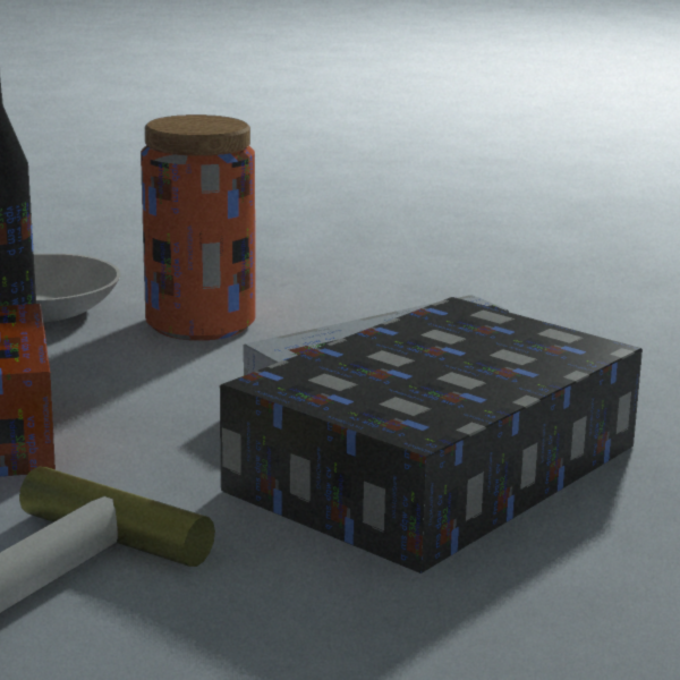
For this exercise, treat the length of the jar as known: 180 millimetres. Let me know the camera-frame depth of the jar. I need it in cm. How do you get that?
Actual size = 18.0 cm (given)
Edge pixels: (197, 115), (197, 340)
Size in pixels = 340 - 115 = 225 px
Focal length ≈ 1470 px
Depth = focal length · actual size / size in pixels = 1470 · 18.0 / 225 = 117.6 cm
